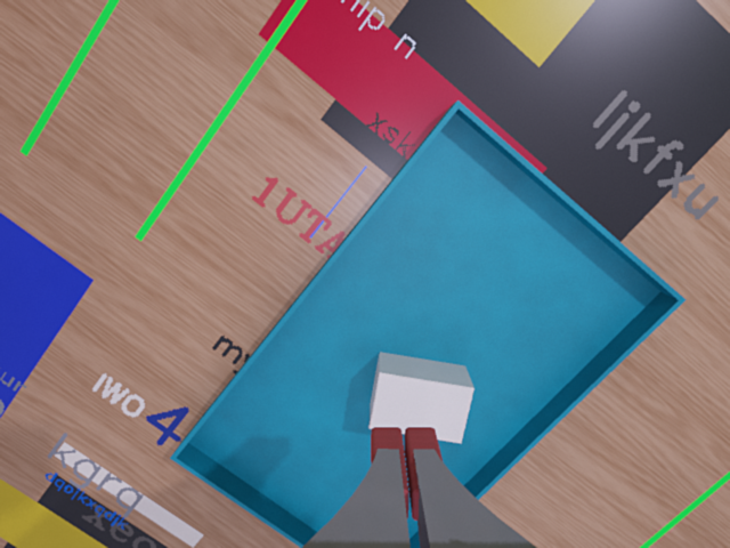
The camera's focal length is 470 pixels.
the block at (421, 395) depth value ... 8.7 inches
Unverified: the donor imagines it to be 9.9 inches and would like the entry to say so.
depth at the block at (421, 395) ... 8.7 inches
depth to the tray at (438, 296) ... 9.3 inches
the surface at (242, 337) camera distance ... 9.7 inches
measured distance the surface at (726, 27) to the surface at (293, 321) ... 9.3 inches
